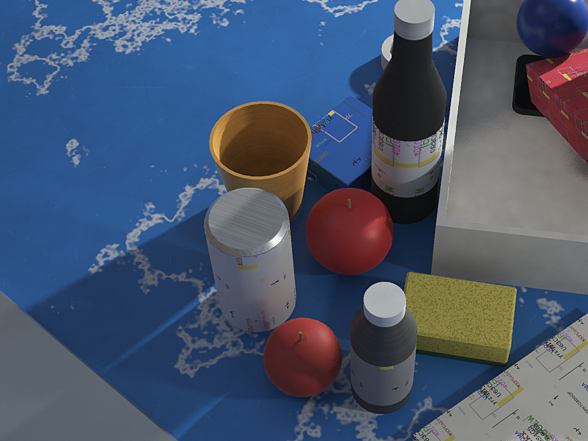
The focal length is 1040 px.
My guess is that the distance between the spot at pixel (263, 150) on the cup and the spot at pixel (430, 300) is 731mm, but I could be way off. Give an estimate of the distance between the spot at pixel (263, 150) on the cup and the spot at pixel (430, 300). approx. 214mm
